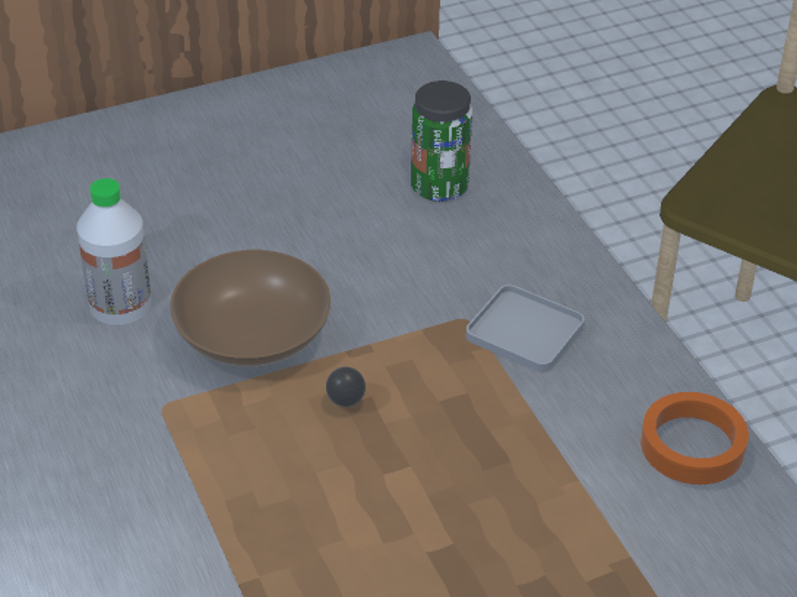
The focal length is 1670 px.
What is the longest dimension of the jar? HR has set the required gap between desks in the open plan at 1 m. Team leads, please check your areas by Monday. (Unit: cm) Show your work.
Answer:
Distance ≈ 186.2 cm
Opposite edges: (438, 201), (443, 81)
Apparent size = sqrt((443 - 438)^2 + (201 - 81)^2) = 120 px
Physical size = distance * apparent size / focal length = 186.2 * 120 / 1670 = 13.4 cm
